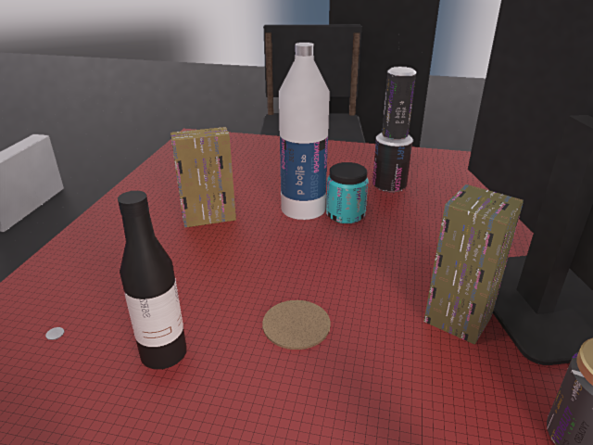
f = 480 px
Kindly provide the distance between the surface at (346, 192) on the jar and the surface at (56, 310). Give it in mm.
505
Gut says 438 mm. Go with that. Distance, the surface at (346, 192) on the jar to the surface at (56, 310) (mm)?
505
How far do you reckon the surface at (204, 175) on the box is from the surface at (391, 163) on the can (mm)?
378
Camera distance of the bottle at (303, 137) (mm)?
836
